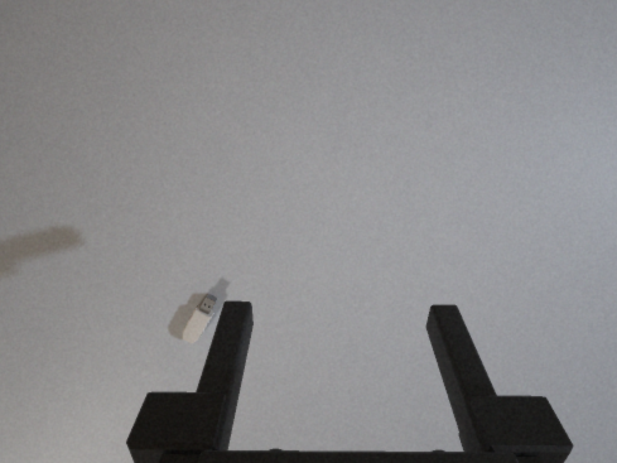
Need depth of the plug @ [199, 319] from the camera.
290 mm from the camera.
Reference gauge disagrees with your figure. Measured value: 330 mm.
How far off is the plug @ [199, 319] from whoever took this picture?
It's 330 mm away.
